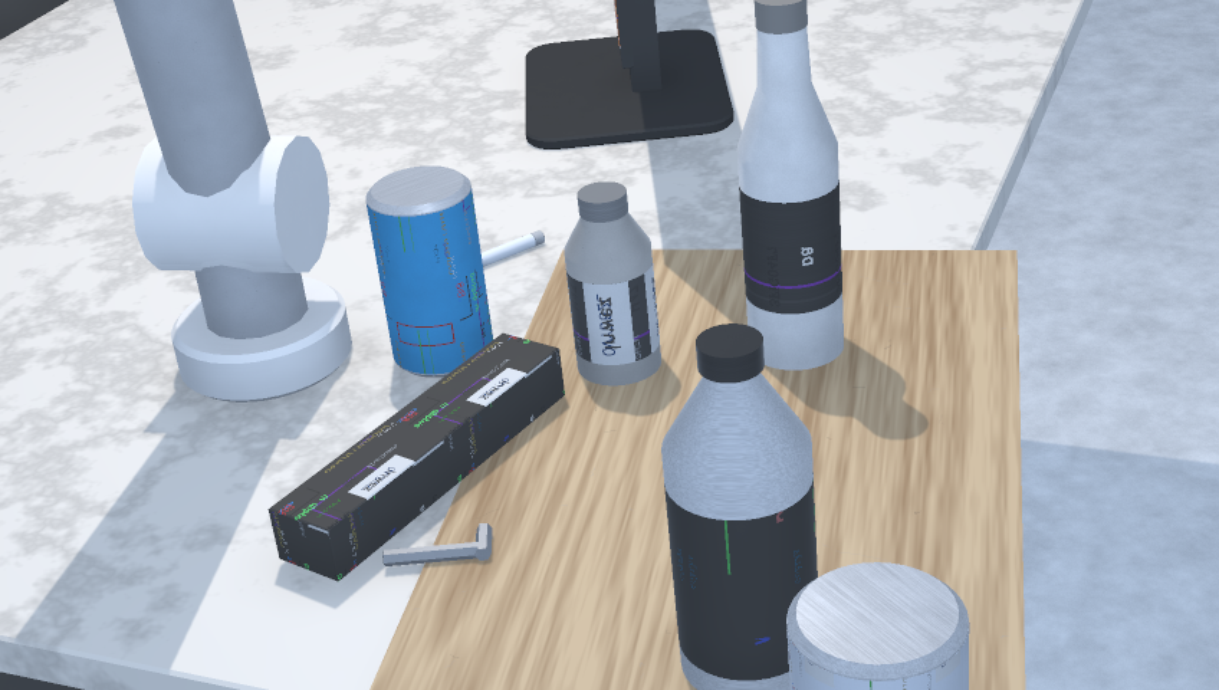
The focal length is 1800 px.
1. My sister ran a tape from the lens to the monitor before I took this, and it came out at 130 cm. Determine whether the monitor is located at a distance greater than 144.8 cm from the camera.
No
